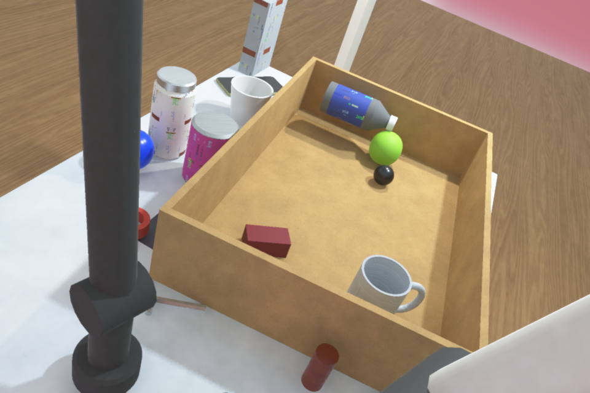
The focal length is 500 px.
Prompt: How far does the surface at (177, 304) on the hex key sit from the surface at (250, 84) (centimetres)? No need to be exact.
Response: 53 cm

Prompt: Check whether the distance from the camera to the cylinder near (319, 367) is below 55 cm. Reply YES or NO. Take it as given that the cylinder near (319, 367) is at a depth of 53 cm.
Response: YES

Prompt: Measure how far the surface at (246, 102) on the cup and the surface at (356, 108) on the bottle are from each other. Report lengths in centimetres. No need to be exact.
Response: 20 cm

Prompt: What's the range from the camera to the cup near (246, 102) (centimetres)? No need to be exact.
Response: 90 cm

